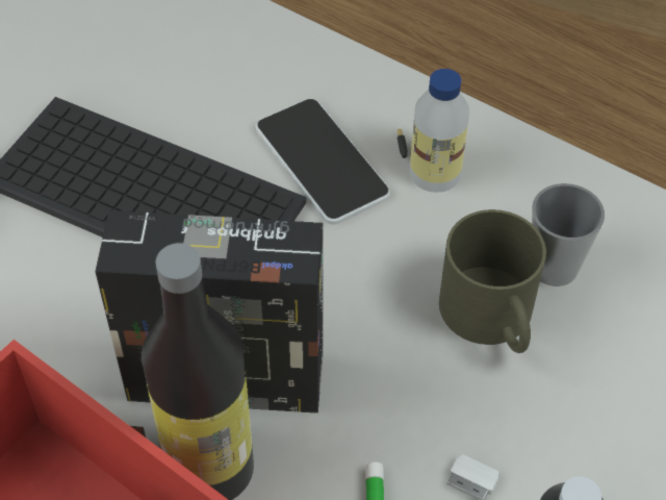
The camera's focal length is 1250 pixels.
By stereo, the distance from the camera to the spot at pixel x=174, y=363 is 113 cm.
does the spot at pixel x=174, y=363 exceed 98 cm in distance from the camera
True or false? true
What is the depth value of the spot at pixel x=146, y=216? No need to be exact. around 125 cm
